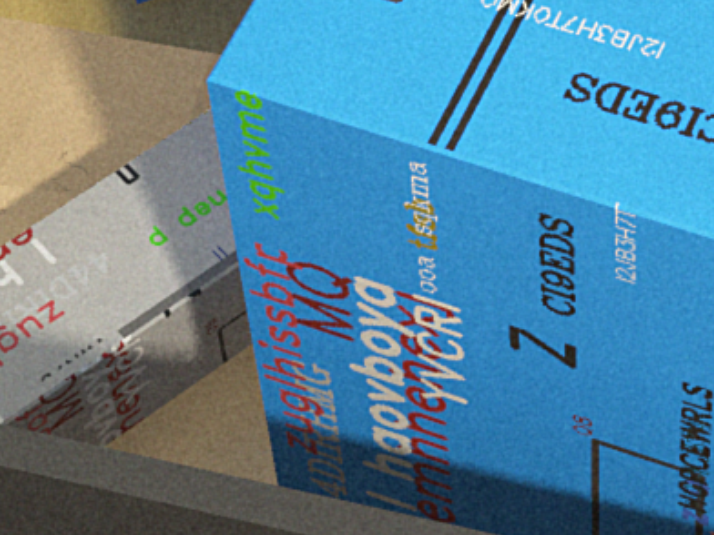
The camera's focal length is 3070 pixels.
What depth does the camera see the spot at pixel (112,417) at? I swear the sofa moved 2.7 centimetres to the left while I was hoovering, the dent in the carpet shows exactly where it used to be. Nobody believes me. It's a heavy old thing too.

~79.9 centimetres

